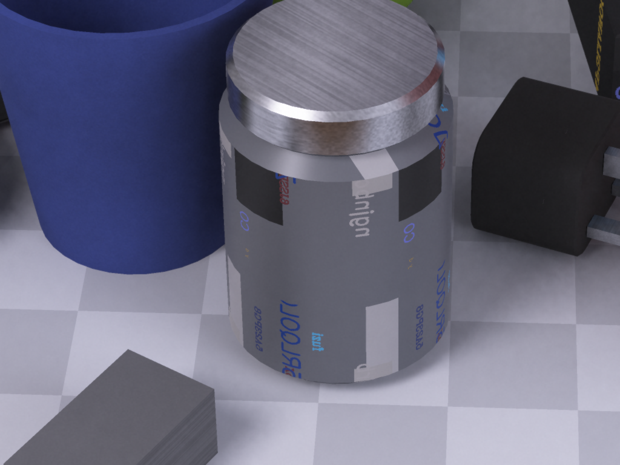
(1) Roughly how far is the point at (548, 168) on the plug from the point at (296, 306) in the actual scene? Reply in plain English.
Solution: 9.5 centimeters or so.
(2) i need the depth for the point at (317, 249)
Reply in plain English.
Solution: 73.6 centimeters, roughly.
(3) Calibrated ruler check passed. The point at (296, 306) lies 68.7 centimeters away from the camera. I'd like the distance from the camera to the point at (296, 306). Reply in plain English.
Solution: The depth is 68.7 centimeters.
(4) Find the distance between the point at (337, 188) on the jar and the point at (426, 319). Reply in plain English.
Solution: It comes to 5.8 centimeters.
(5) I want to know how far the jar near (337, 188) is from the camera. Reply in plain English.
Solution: That's 66 centimeters.
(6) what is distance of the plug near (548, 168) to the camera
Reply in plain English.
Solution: The camera is 72.8 centimeters from the plug near (548, 168).
